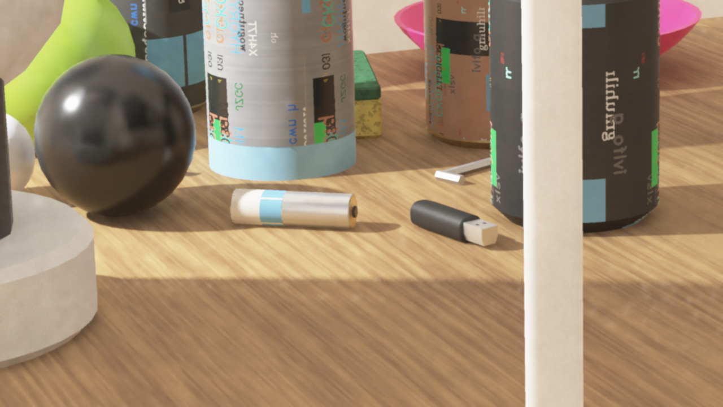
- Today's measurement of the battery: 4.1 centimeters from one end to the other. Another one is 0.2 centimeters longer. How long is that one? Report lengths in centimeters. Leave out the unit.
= 4.3
